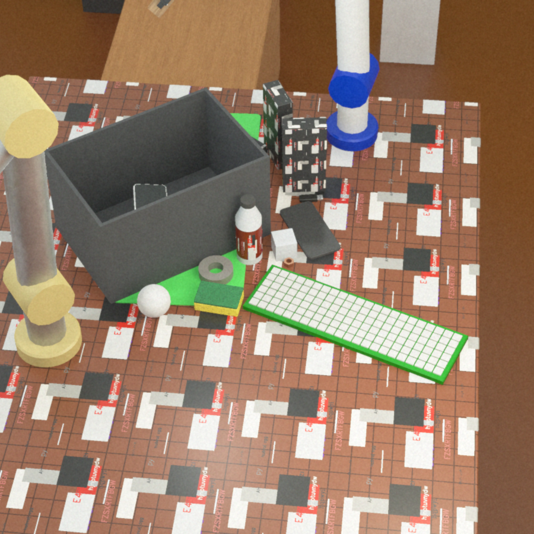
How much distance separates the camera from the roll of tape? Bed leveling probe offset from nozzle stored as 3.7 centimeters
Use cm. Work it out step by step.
Actual size ~ 7.1 cm
Endpoints: (198, 269), (232, 269)
Apparent size = 232 - 198 = 34 px
Focal length ~ 1400 px
Distance = focal length * actual size / apparent size = 1400 * 7.1 / 34 = 292.4 cm
